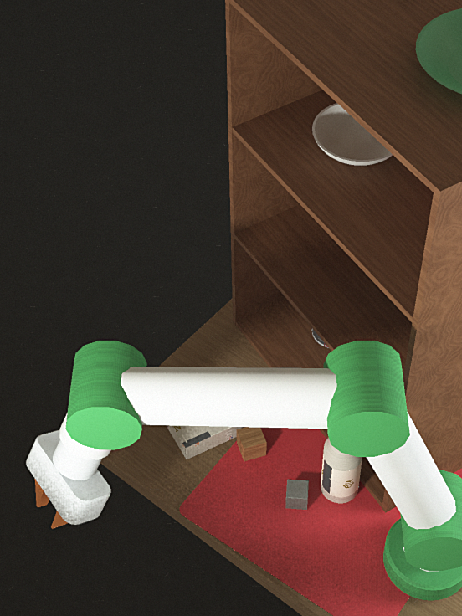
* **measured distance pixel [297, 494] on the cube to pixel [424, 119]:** 0.568 m.
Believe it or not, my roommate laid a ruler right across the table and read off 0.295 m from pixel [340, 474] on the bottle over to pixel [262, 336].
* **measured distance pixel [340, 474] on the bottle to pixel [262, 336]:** 0.295 m.
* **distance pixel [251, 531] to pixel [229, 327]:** 0.341 m.
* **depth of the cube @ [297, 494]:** 1.437 m.
